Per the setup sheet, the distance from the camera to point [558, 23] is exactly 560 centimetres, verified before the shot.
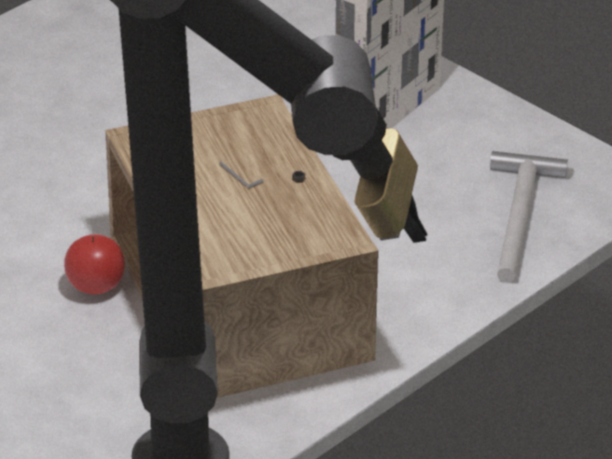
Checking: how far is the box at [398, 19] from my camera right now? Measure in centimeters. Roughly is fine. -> 380
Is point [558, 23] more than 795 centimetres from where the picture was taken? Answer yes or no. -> No.
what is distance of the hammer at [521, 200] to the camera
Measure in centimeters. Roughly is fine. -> 373
